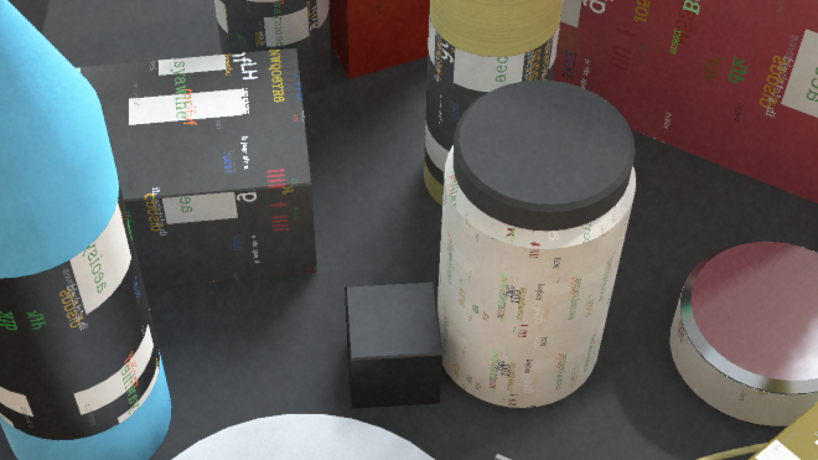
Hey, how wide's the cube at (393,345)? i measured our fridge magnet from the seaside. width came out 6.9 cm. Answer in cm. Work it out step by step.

Depth ≈ 59.1 cm
Opposite edges: (347, 347), (440, 342)
Apparent size = sqrt((440 - 347)^2 + (347 - 342)^2) = 93 px
Focal length ≈ 1350 px
Real size = depth * apparent size / focal length = 59.1 * 93 / 1350 = 4.1 cm
